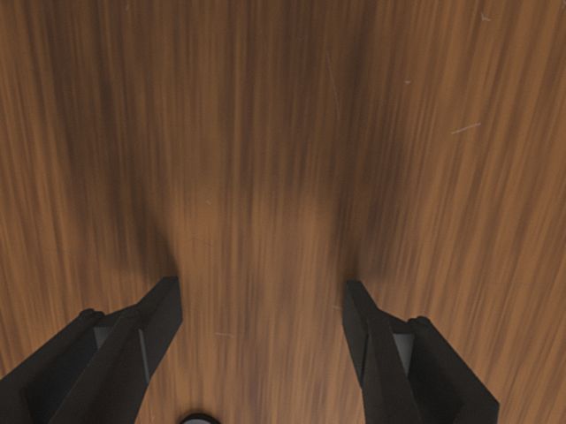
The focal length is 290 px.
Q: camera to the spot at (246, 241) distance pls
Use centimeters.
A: Roughly 13 cm
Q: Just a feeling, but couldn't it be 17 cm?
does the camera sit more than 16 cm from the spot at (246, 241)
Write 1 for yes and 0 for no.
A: 0
